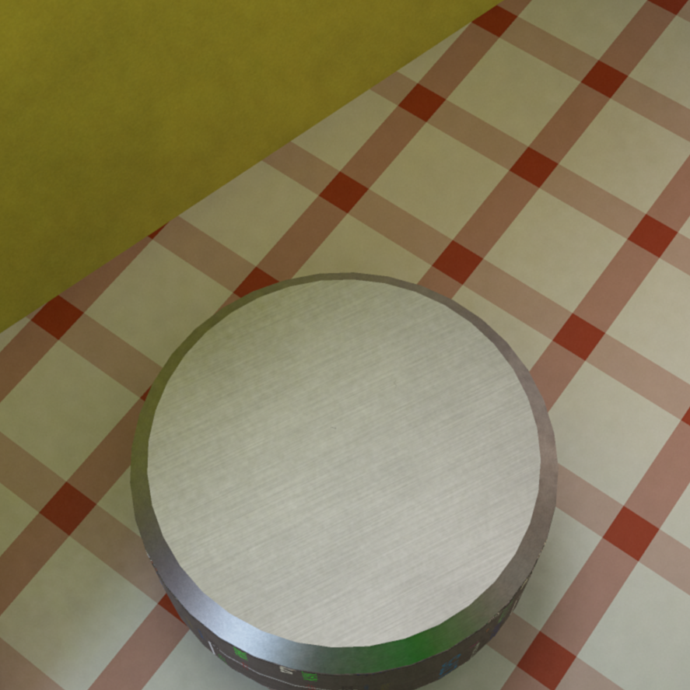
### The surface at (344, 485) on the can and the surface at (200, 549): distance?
Looks like 3 centimetres.

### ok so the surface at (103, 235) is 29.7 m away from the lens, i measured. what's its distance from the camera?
29.7 m can't be right. It looks like about 29.7 centimetres.

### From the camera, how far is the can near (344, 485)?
The depth is 24.4 centimetres.

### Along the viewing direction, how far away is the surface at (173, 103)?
Estimated at 27.7 centimetres.

